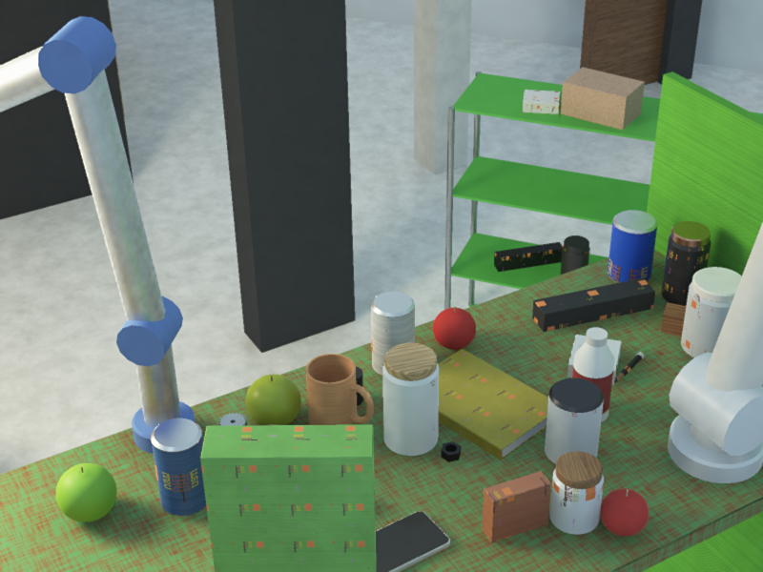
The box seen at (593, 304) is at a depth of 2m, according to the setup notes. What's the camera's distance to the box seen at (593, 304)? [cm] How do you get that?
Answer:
Depth ≈ 200.0 cm (given)
No estimate is needed, so the answer is 200.0 cm.
